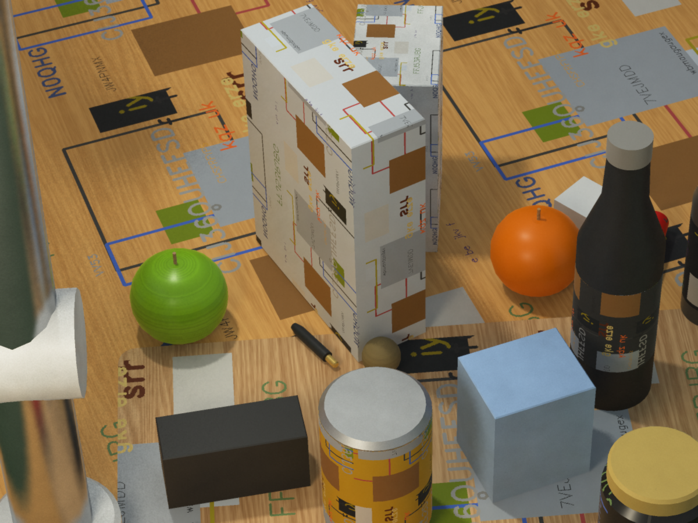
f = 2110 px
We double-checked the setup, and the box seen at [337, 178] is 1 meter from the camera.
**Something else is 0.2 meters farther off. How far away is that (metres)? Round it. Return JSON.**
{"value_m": 1.2}

